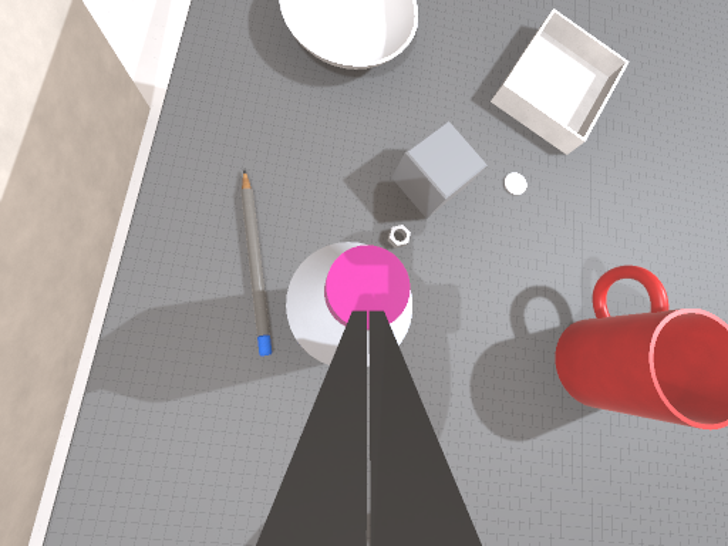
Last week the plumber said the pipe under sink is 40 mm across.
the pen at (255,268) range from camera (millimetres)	286
